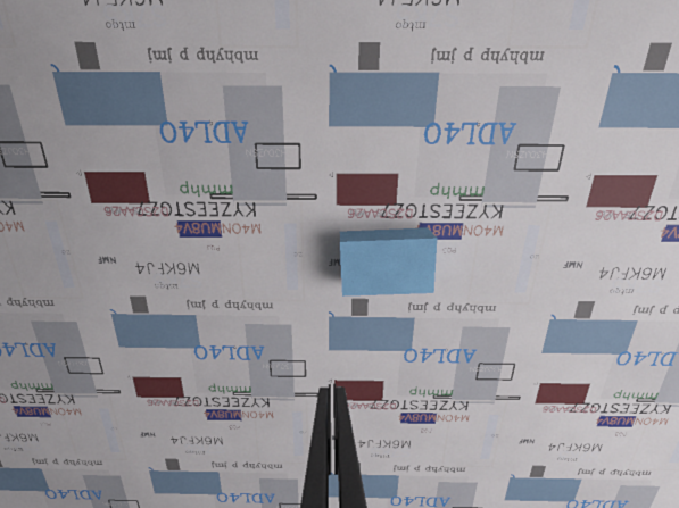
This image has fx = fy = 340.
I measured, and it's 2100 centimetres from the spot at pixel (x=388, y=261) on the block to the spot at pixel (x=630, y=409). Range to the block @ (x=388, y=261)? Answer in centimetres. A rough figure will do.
Estimated at 20 centimetres.
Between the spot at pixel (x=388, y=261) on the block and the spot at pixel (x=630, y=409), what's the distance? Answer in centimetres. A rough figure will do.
About 24 centimetres, going by the photo. Is 2100 centimetres a typo?
